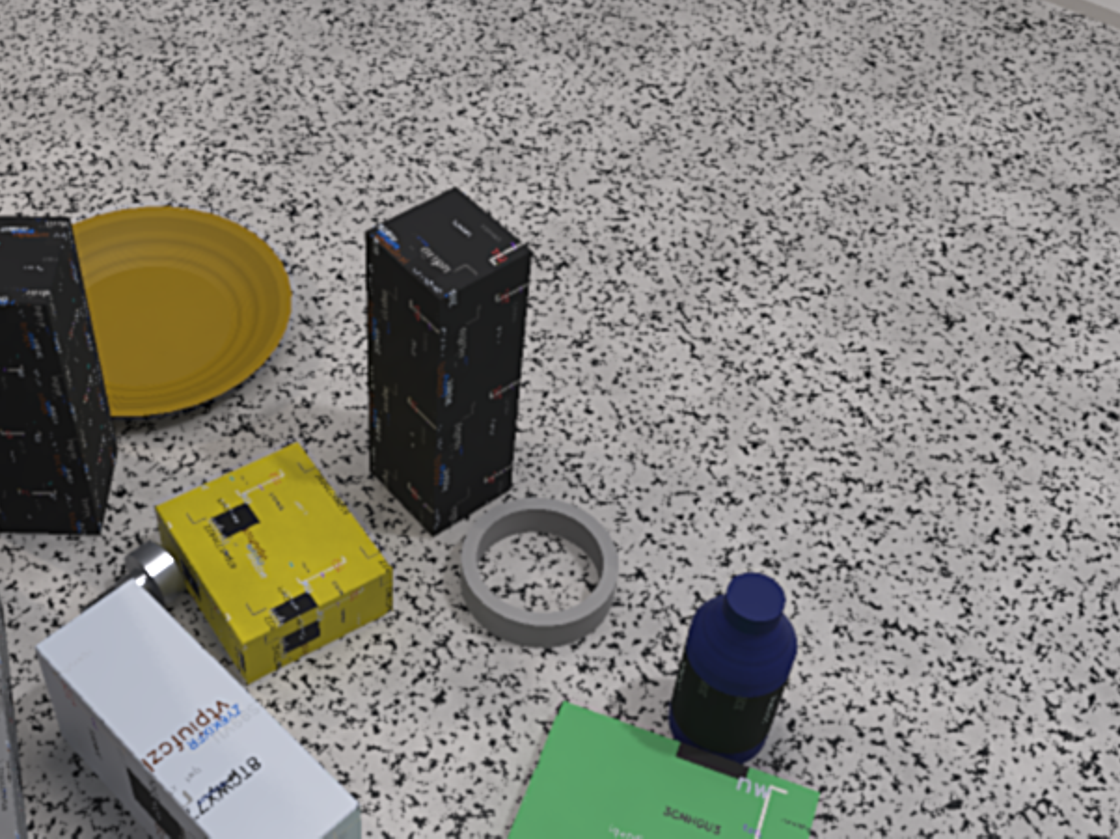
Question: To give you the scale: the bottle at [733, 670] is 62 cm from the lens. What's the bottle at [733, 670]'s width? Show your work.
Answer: Depth = 62.0 cm (from the question)
Edges: (684, 645), (786, 681)
Size in pixels = √((786 - 684)² + (681 - 645)²) = 108 px
Focal length ≈ 1540 px
Actual size = depth × size in pixels / focal length = 62.0 × 108 / 1540 = 4.3 cm
